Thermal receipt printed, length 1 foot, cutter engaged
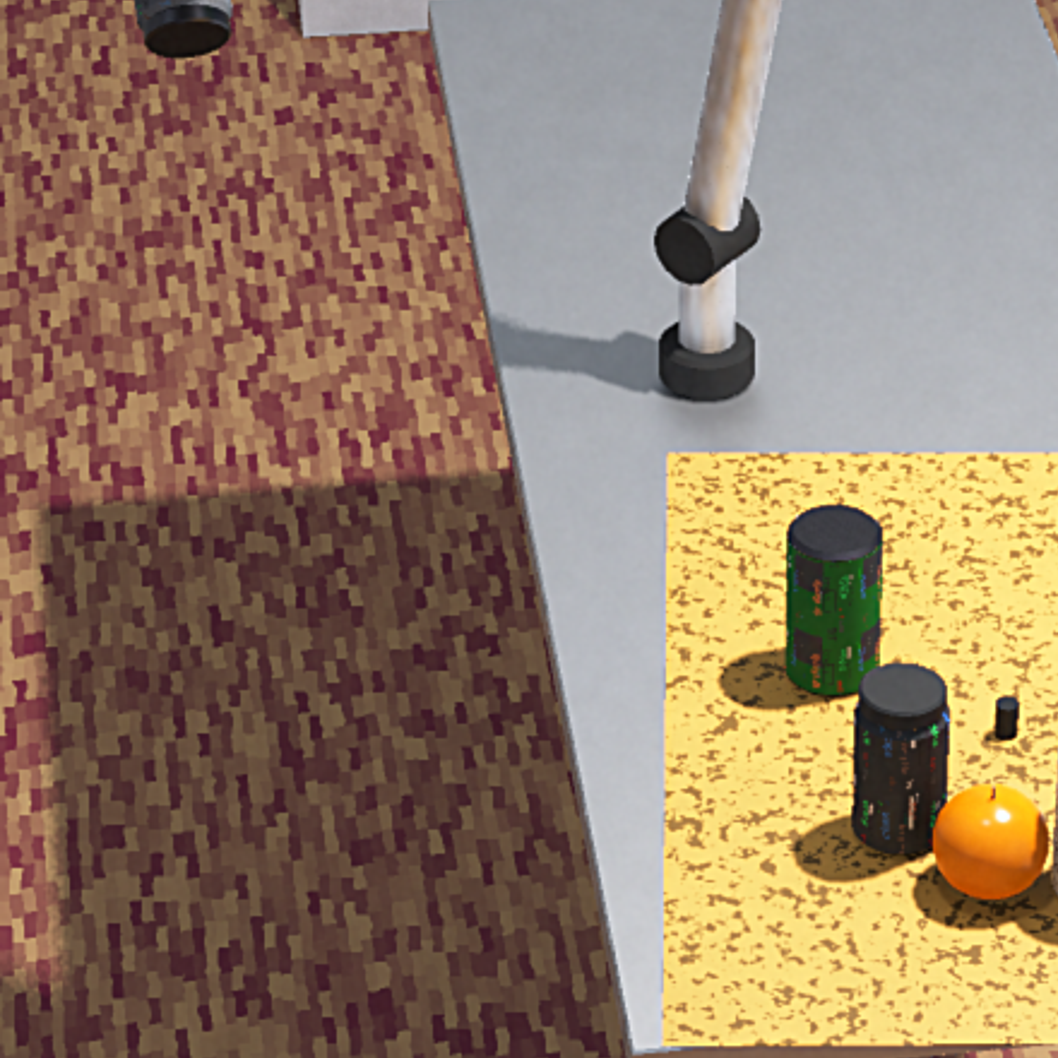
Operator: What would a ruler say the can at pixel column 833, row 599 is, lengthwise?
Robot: Somewhere around 0.4 feet.
